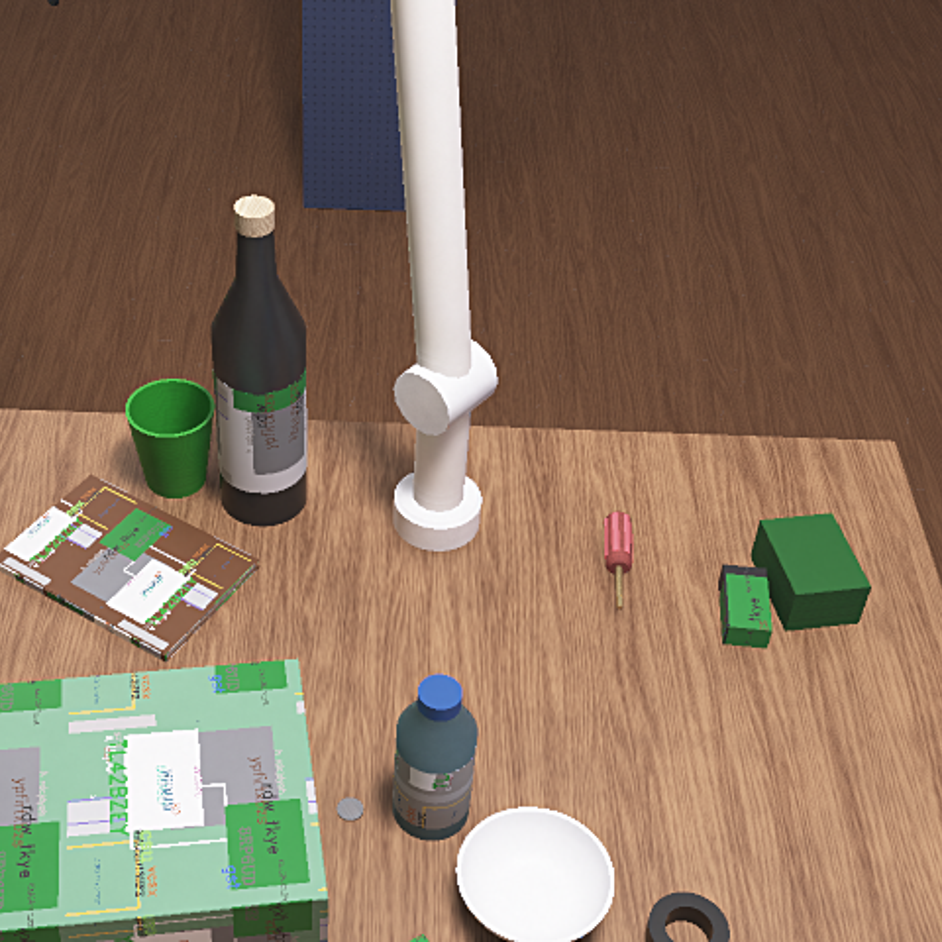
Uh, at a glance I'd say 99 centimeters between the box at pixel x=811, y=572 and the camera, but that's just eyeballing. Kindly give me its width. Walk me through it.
Distance ~ 126.7 cm
Opposite edges: (770, 589), (852, 552)
Apparent size = sqrt((852 - 770)**2 + (589 - 552)**2) = 90 px
Focal length ~ 1560 px
Physical size = distance * apparent size / focal length = 126.7 * 90 / 1560 = 7.3 cm
